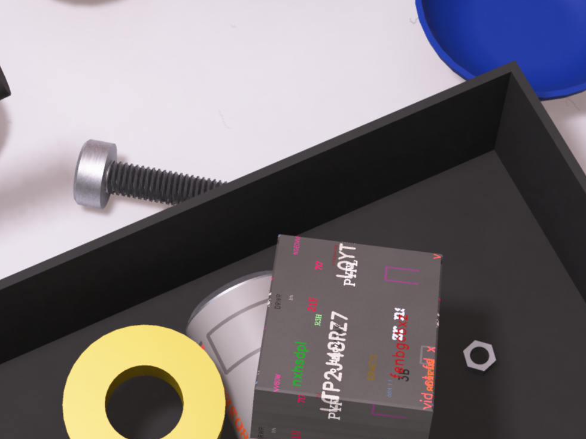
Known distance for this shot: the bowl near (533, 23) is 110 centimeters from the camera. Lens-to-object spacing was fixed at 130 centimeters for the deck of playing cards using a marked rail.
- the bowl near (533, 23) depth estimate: 110 centimeters
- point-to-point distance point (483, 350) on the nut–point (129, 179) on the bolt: 21.3 centimeters
